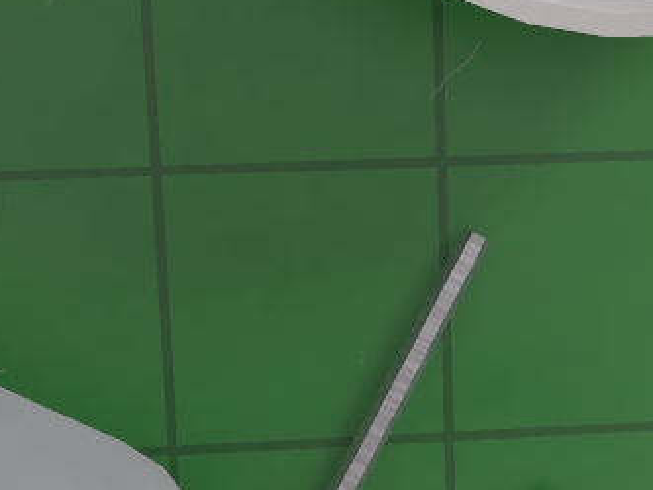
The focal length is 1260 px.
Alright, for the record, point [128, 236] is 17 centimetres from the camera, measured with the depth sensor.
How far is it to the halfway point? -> 8.5 centimetres
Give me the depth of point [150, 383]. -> 17.2 centimetres
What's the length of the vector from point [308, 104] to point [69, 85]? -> 3.1 centimetres
